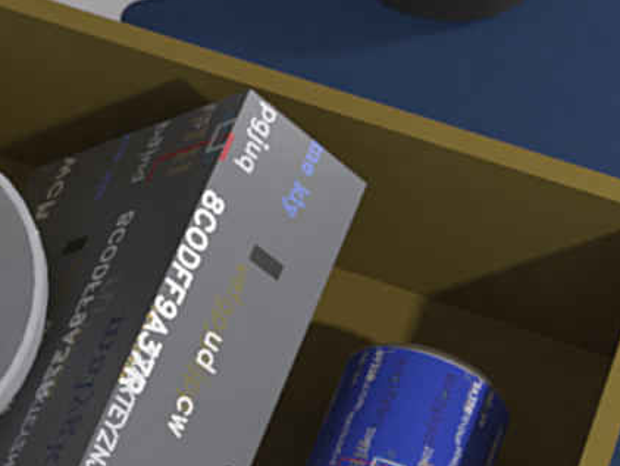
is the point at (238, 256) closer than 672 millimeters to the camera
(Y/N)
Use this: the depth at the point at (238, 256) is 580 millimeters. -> Y
